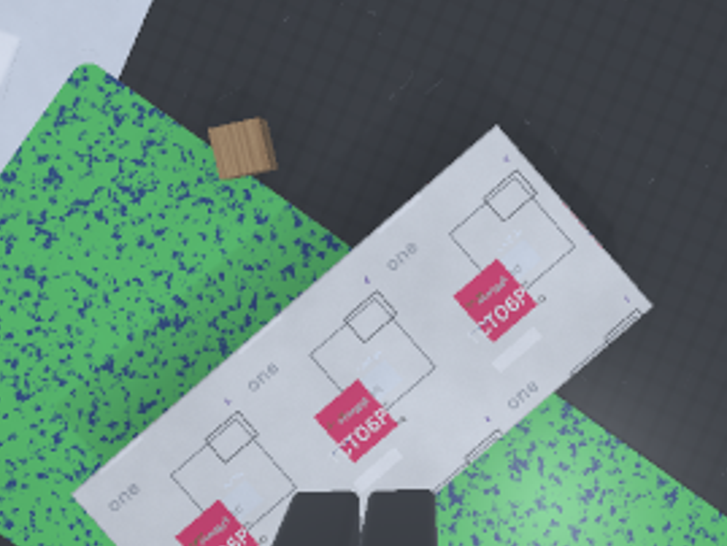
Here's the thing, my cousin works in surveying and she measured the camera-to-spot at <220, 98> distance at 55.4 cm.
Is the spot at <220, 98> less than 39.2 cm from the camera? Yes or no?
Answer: No
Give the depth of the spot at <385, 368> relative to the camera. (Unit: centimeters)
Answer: ~48.9 cm
